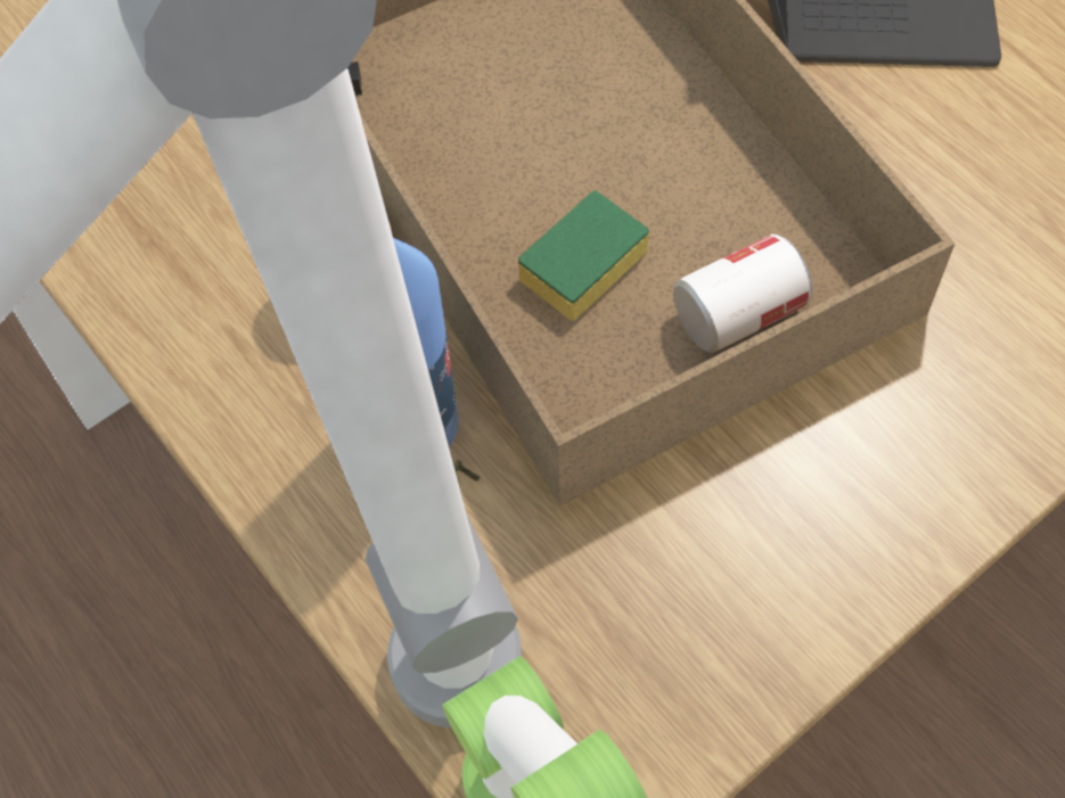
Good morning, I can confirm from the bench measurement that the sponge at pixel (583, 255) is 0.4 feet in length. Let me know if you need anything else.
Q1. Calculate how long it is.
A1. 0.4 feet end to end.

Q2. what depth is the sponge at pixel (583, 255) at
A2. It's 4.8 feet away.

